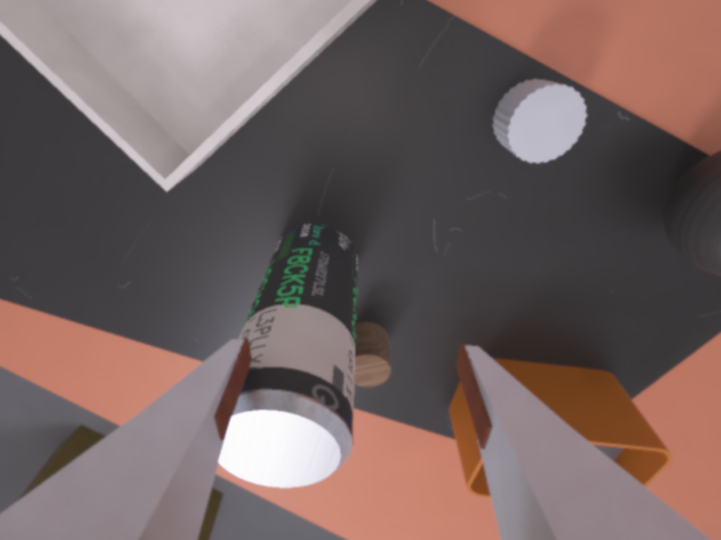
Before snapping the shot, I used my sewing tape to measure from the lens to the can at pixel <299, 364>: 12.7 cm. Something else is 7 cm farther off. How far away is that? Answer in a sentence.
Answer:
That comes to 19.7 cm.
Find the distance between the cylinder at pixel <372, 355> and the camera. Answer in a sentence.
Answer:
It's 24.1 cm away.
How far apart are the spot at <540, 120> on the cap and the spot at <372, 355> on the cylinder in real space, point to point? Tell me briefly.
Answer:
16 cm
